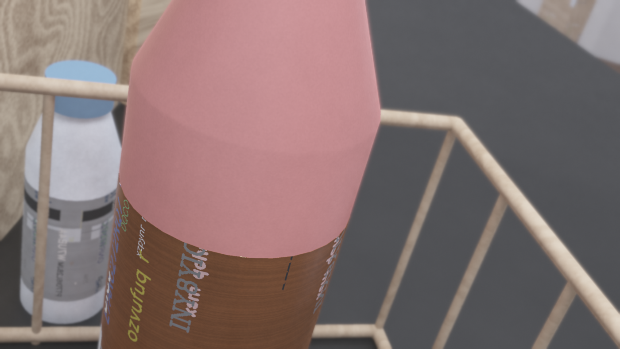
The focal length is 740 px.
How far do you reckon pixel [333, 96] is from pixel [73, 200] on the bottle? approx. 18.1cm
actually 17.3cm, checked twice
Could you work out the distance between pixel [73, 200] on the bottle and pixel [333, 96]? 17.3cm
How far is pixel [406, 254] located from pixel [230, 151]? approx. 20.2cm
